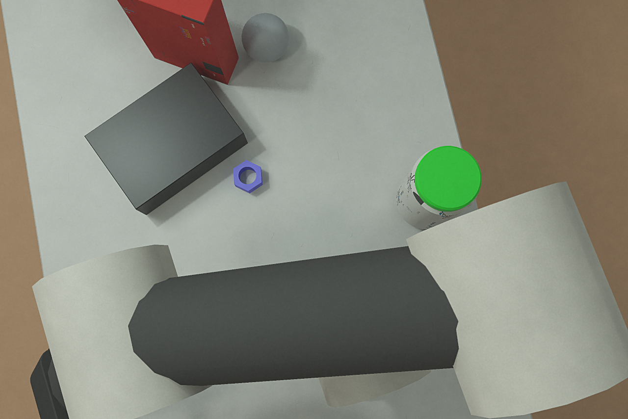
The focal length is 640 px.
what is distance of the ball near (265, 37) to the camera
28.9 in.
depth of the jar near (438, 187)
24.4 in.
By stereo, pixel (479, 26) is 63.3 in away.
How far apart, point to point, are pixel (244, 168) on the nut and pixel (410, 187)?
8.3 in.
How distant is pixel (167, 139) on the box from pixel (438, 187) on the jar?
12.2 in.
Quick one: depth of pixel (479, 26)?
63.3 in.
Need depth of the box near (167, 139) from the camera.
28.5 in.
